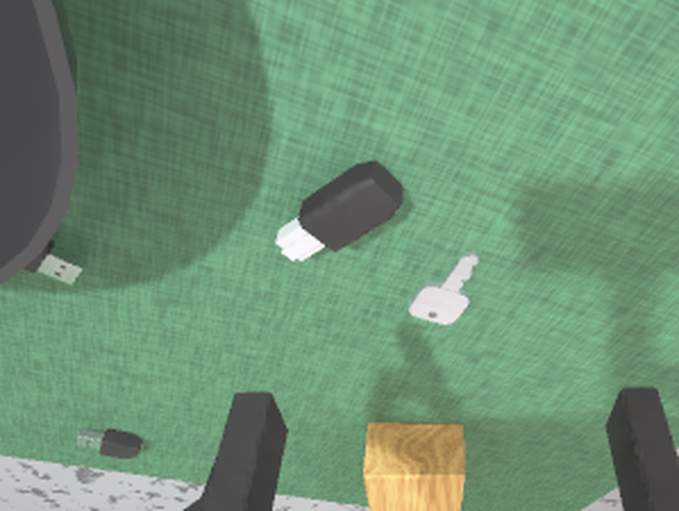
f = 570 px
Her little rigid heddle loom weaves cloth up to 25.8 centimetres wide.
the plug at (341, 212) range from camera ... 18.4 centimetres
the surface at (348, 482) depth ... 37.1 centimetres
